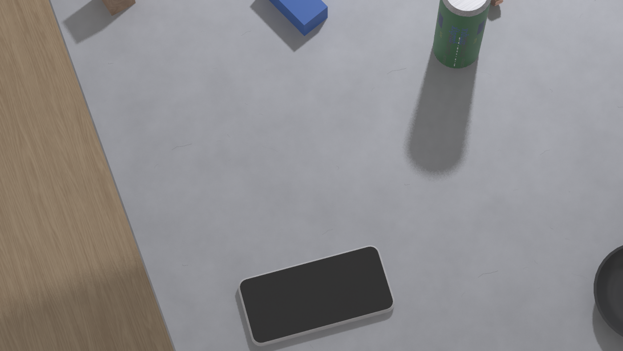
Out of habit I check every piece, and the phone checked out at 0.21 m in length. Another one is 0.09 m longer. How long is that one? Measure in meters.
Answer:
0.3 m
